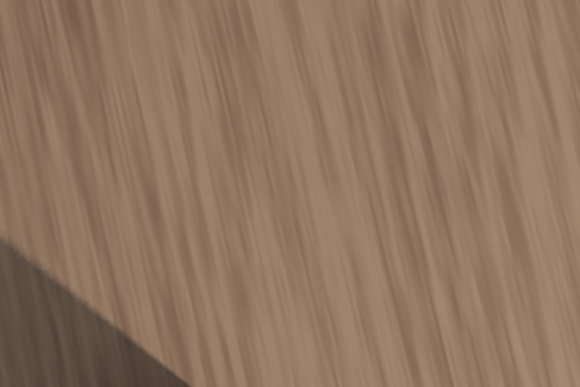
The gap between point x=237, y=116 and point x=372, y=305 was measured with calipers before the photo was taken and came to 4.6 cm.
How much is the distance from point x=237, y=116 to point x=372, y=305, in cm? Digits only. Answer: 4.6
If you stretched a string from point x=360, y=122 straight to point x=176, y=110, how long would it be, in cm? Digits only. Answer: 3.6
